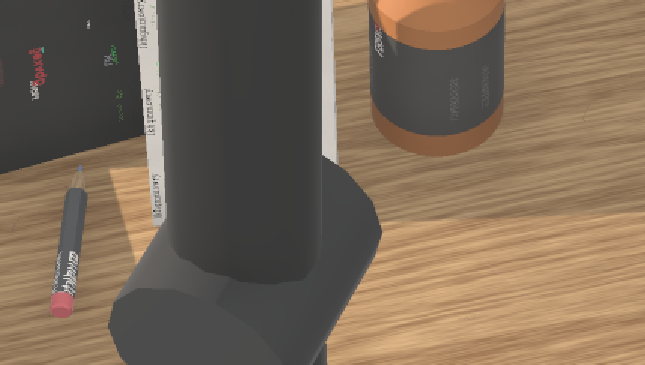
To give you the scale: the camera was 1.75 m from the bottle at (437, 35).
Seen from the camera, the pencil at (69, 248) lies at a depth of 1.77 m.
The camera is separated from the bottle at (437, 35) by 1.75 m.
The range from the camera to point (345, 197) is 1.59 m.
